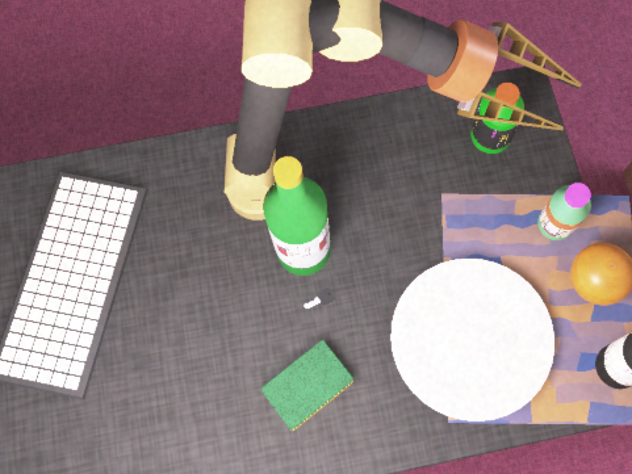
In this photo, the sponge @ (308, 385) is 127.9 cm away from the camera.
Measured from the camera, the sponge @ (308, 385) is 127.9 cm away.
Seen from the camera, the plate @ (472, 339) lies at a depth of 131.7 cm.
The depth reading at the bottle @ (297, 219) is 112.5 cm.
